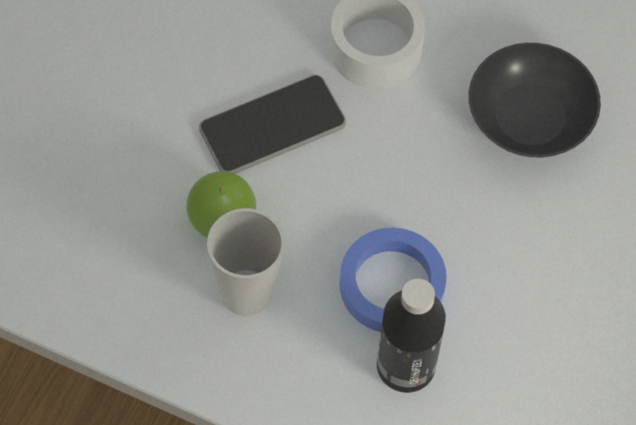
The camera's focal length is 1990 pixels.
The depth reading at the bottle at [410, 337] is 1.85 meters.
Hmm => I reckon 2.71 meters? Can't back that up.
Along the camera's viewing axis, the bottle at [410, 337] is 1.85 meters out.
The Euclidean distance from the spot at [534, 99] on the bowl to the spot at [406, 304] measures 0.38 meters.
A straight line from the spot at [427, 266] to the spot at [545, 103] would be 0.24 meters long.
